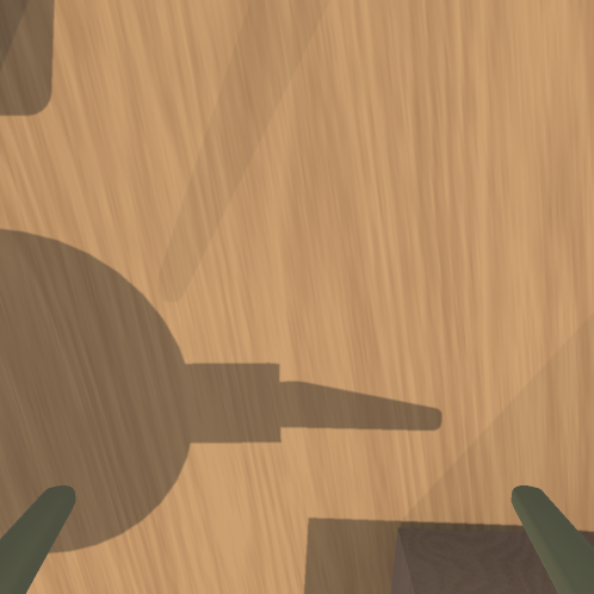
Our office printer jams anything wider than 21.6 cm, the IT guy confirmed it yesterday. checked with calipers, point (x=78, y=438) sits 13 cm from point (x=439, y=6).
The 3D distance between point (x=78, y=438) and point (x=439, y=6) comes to 13 cm.
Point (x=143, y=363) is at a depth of 14.9 cm.
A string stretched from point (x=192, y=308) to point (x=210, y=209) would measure 2.4 cm.
